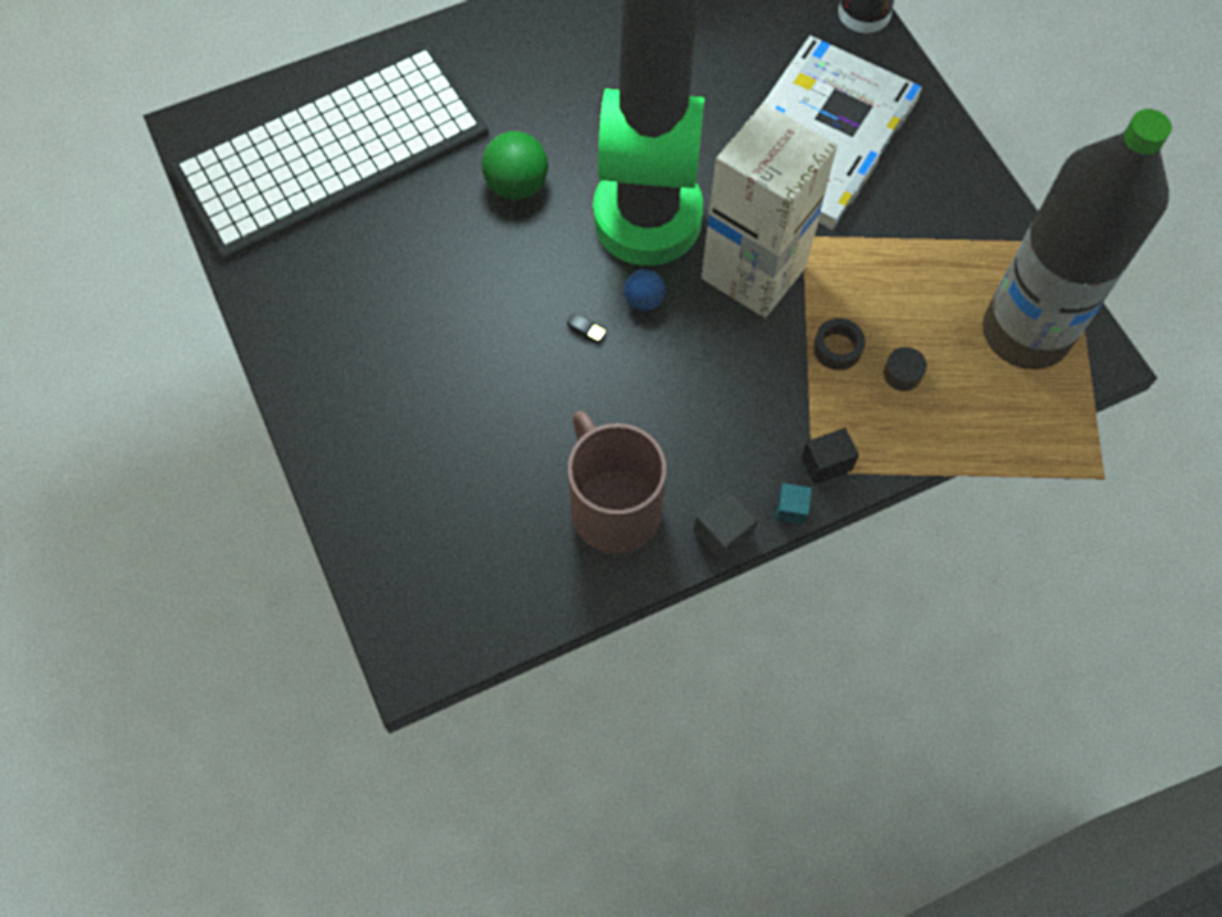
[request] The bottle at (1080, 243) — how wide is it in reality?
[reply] around 0.086 meters
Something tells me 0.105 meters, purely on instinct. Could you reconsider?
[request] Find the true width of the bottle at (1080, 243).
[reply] around 0.086 meters
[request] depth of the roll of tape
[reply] around 1.231 meters
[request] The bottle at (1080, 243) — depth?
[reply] around 1.037 meters
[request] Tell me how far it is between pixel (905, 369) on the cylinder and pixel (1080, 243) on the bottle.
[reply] around 0.215 meters
